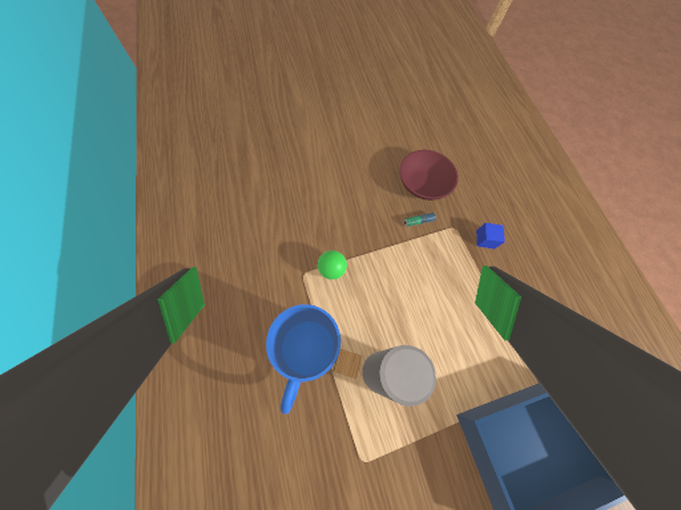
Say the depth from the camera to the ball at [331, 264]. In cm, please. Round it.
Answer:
about 40 cm
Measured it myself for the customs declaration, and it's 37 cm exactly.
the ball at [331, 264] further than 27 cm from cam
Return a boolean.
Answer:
true
